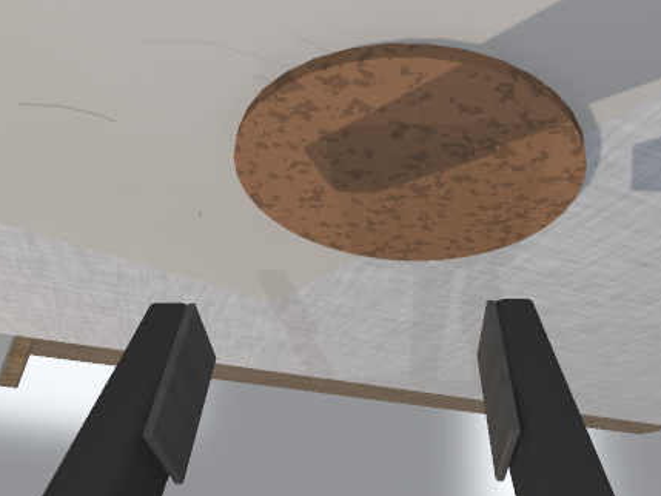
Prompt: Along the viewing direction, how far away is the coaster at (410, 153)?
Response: 132 mm

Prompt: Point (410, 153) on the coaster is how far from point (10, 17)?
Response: 89 mm

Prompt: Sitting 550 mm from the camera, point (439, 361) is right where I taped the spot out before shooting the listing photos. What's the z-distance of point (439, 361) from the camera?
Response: 550 mm

